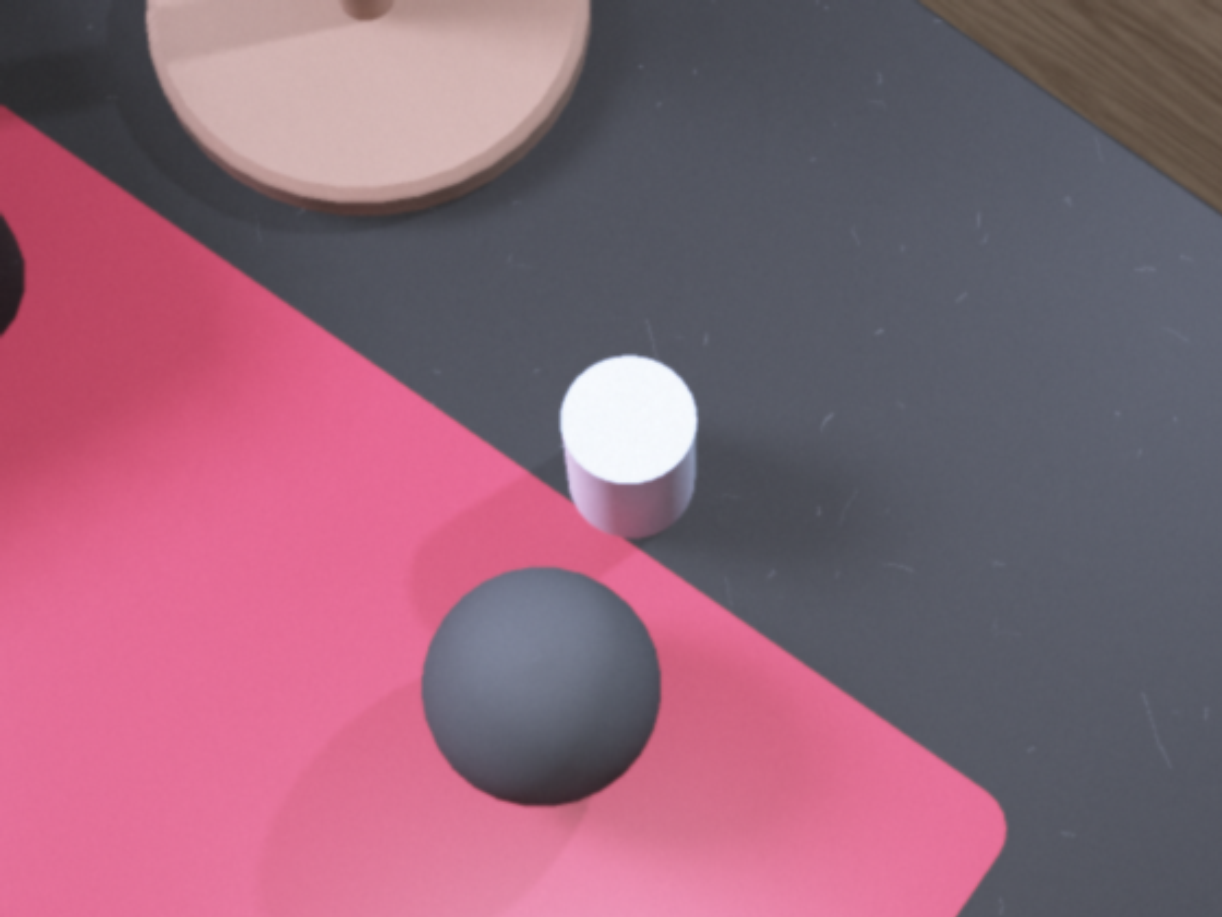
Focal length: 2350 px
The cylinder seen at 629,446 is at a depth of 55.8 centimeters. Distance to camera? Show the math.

Distance from the camera = 55.8 cm (your figure)
Answer: 55.8 cm
